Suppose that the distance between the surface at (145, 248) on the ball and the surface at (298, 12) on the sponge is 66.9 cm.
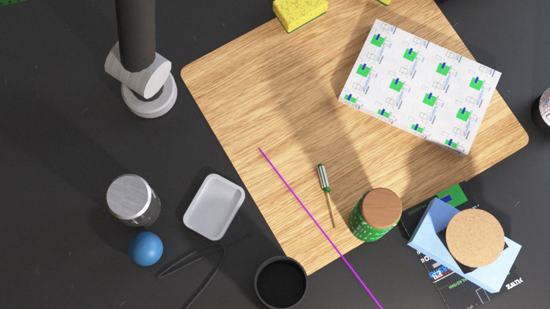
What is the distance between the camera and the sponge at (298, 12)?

167.9 cm

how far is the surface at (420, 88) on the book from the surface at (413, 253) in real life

39.4 cm

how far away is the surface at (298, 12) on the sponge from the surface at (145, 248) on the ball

66.9 cm

